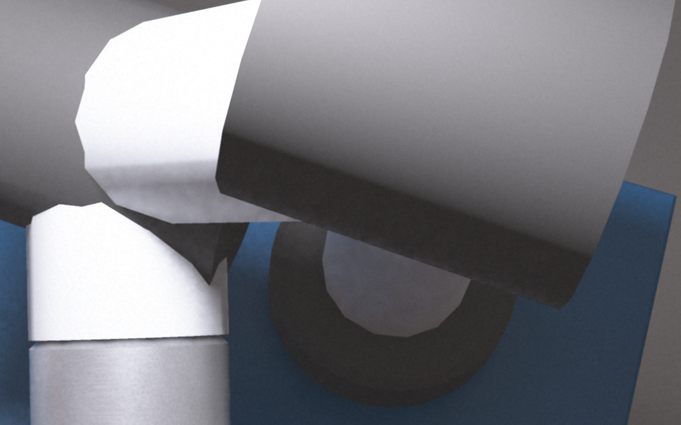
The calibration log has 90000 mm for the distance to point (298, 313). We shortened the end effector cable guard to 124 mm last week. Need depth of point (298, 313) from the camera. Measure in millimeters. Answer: I think there's been a mix-up: it looks like 710 mm, not 90000 mm.
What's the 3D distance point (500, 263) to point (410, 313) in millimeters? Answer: 291 mm
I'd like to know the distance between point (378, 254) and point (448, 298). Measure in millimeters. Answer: 60 mm
